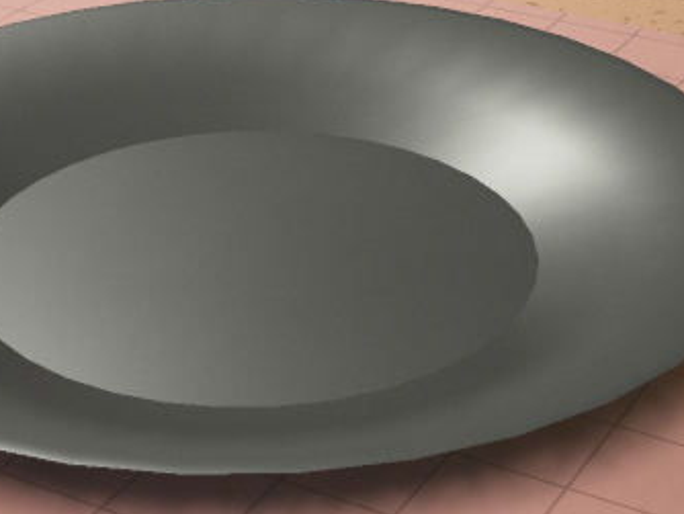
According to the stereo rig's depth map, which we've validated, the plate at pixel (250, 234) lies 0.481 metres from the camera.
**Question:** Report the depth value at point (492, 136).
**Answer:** 0.519 metres

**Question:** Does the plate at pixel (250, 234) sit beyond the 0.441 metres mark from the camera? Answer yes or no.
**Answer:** yes

